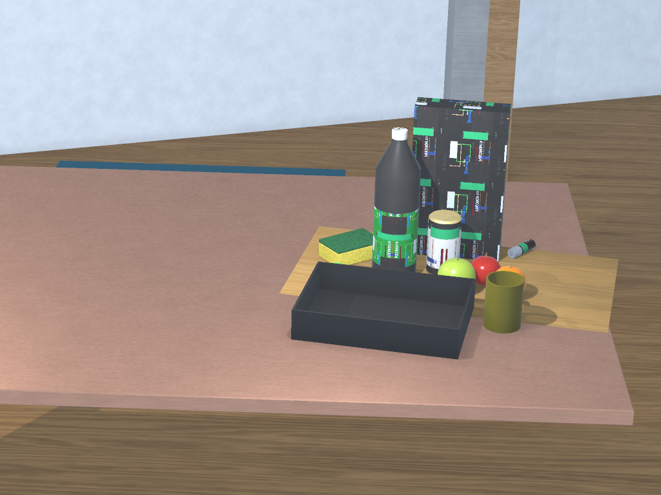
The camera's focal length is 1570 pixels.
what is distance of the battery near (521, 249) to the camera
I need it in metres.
3.2
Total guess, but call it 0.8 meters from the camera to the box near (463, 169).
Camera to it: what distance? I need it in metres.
3.1
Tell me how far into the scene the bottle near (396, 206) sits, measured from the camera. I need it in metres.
3
